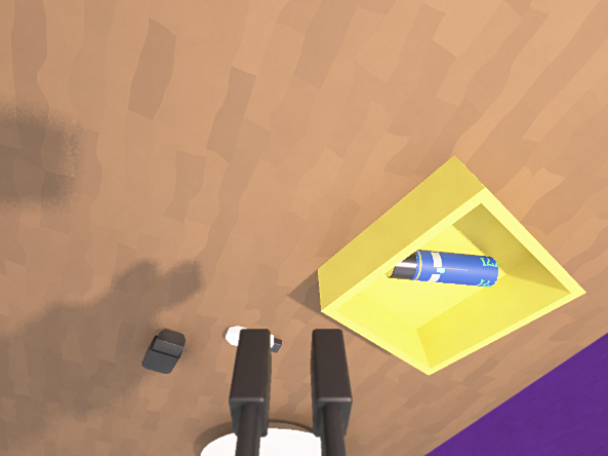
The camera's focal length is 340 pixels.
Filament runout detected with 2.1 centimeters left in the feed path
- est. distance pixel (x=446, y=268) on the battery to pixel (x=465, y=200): 6.4 centimeters.
